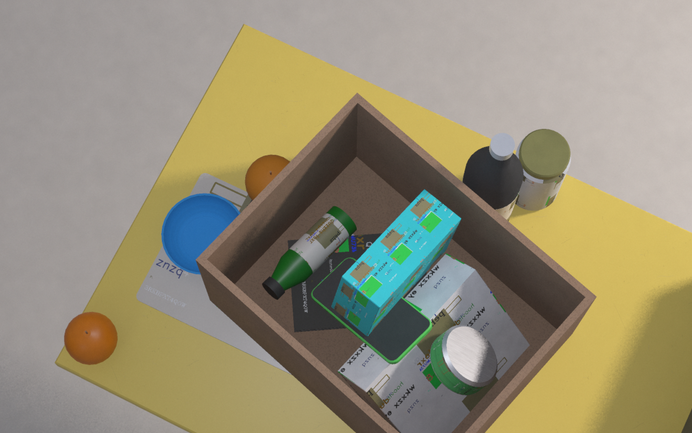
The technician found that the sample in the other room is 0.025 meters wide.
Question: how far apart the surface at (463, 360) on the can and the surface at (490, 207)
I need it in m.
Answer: 0.19 meters

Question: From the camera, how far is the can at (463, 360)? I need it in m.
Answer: 1.97 meters

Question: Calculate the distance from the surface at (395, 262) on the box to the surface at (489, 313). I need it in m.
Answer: 0.18 meters

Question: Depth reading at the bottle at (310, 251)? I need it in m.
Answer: 2.09 meters

